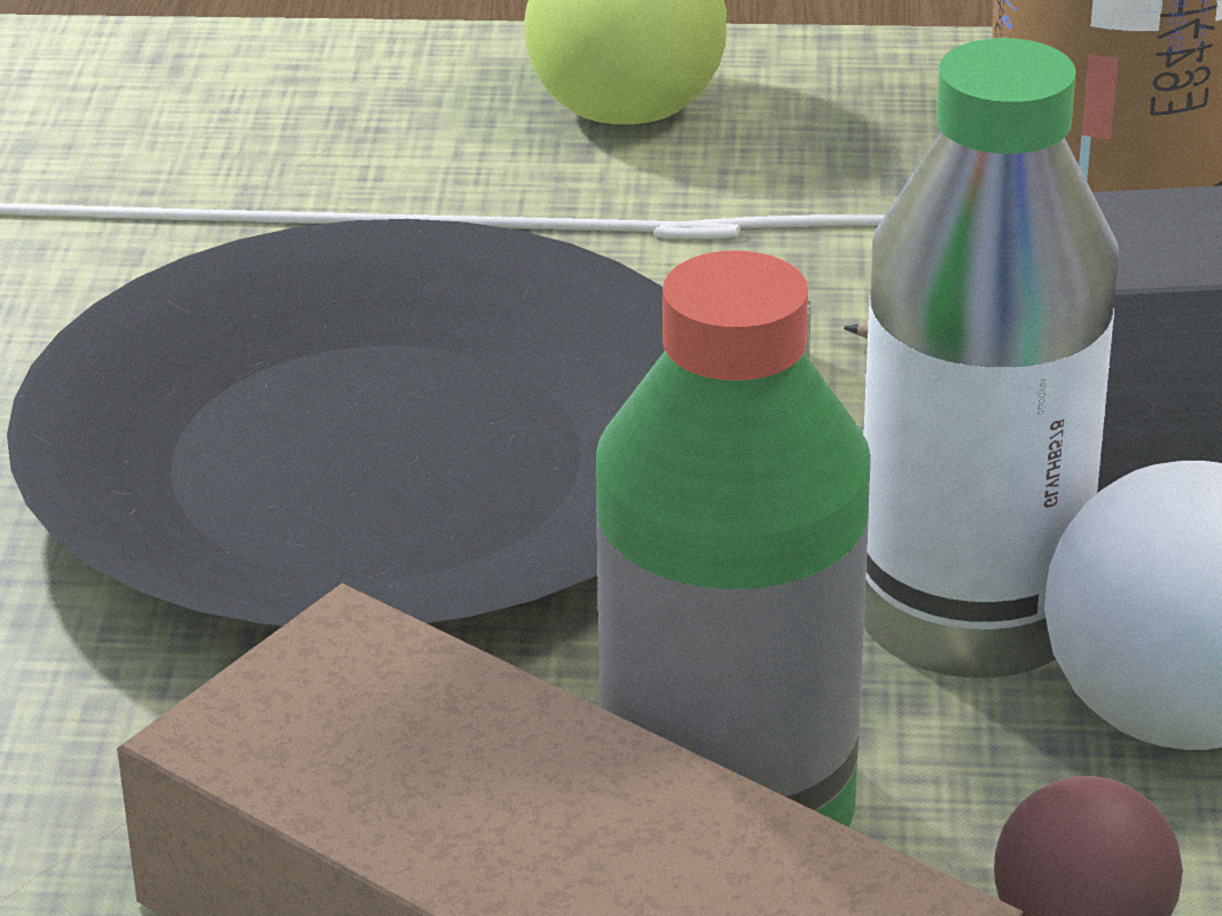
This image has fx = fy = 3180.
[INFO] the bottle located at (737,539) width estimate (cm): 5.7
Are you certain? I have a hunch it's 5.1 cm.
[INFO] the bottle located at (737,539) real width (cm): 5.7
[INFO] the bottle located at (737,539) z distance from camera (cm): 65.8
